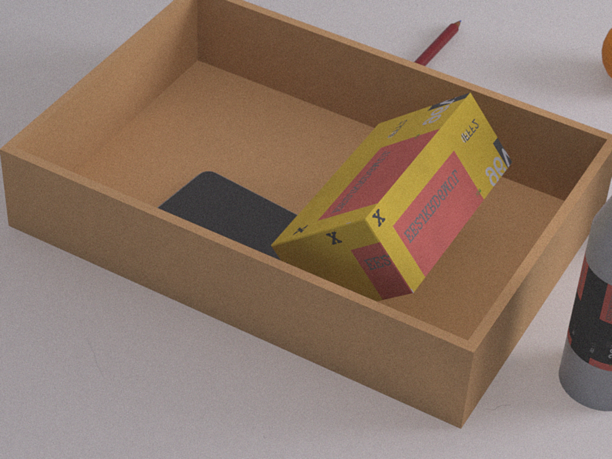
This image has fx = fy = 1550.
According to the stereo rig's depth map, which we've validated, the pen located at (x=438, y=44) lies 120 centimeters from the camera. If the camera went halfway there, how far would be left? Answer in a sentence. It works out to 60 centimeters.
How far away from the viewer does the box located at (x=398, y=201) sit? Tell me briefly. 93.2 centimeters.
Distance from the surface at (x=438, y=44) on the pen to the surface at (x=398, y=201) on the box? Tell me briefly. Straight line: 30 centimeters.
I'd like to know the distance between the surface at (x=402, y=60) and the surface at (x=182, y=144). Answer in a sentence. It comes to 16.7 centimeters.
